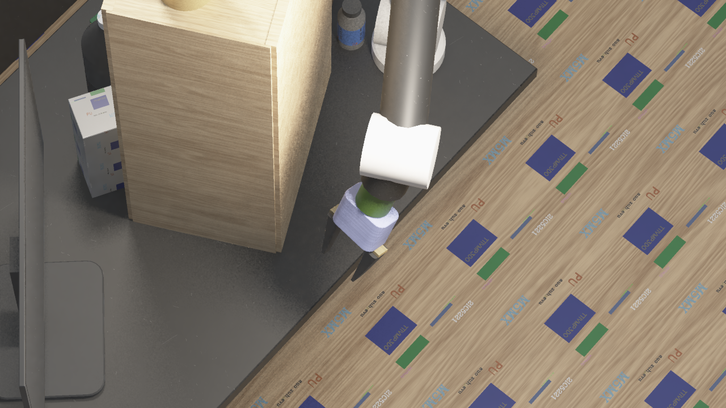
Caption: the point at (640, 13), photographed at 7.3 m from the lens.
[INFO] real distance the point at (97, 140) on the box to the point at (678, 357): 1.68 m
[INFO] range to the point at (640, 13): 7.3 m
